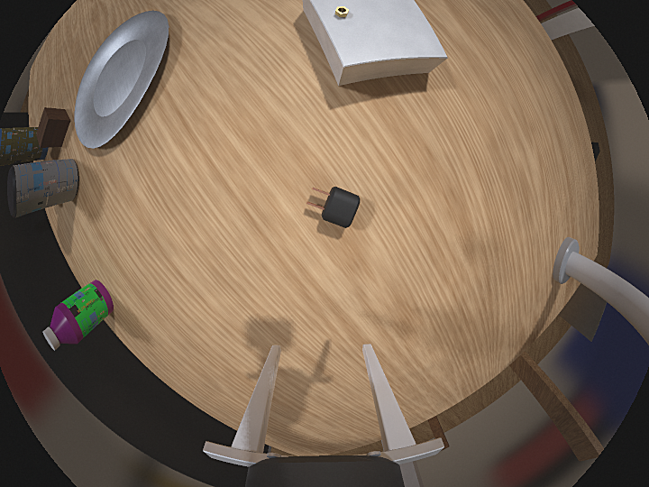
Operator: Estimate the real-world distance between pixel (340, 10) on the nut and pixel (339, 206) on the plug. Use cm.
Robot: Approx. 17.2 cm.
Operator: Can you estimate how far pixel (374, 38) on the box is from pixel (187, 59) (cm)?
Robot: Approx. 18.7 cm.
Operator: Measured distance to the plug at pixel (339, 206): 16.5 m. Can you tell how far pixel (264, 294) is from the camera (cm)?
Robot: Approx. 21.5 cm.
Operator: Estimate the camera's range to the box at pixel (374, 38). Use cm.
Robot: Approx. 11.2 cm.
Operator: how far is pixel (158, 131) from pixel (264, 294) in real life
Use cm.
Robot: Approx. 21.2 cm.
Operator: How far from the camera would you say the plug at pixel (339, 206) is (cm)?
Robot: Roughly 16.5 cm. The 16.5 m figure must have the wrong number or unit.
